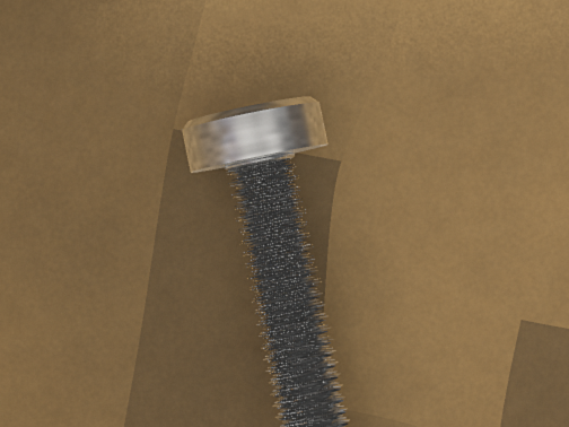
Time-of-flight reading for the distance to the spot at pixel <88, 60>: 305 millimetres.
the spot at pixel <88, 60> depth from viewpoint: 305 millimetres.
